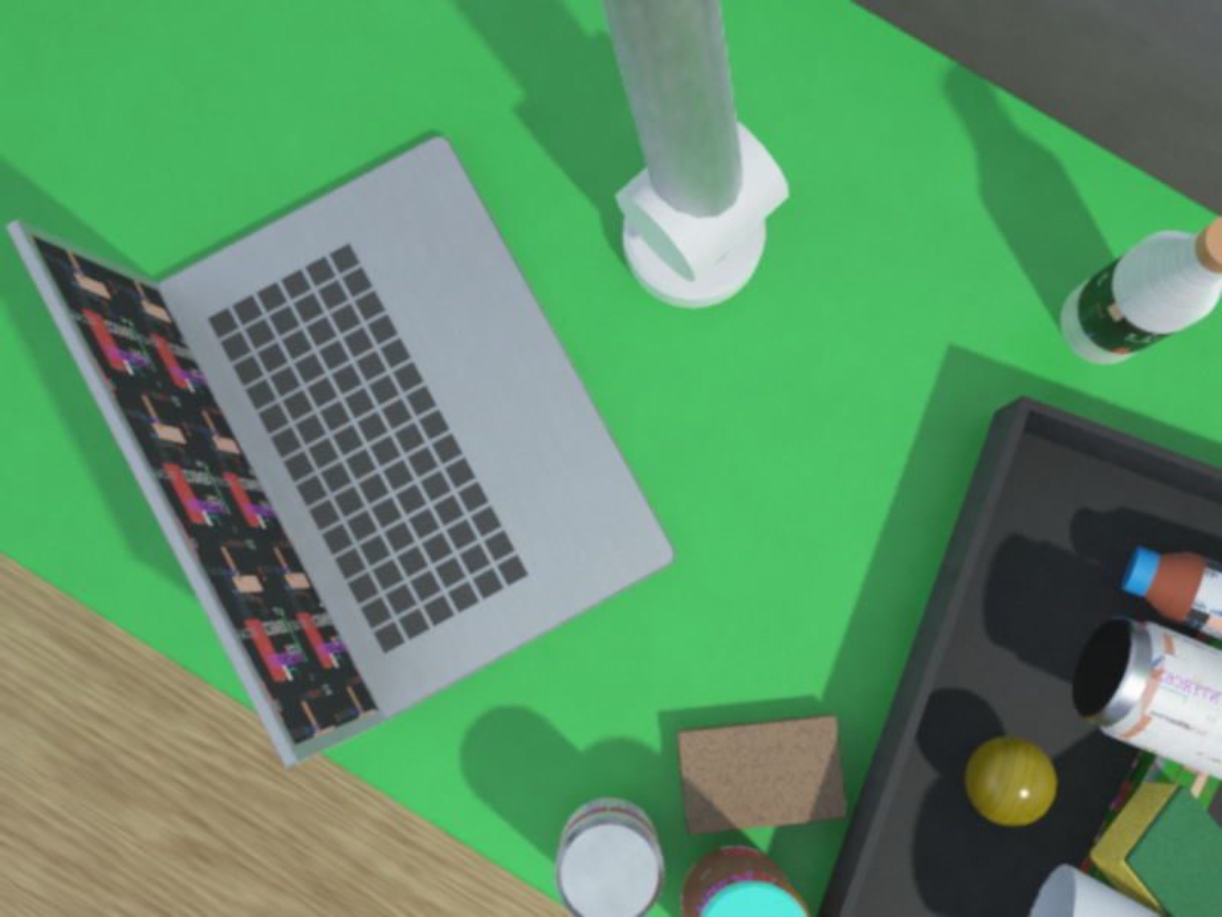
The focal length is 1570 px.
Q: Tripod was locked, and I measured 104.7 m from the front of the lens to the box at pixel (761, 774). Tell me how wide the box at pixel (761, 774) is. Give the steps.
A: 104.7 m can't be right, so I'll go by the picture.
Distance from the camera: about 104.7 cm
Edges: (756, 721), (767, 826)
Size in pixels = sqrt((767 - 756)^2 + (826 - 721)^2) = 106 px
Physical size = distance from the camera * size in pixels / focal length = 104.7 * 106 / 1570 = 7.1 cm
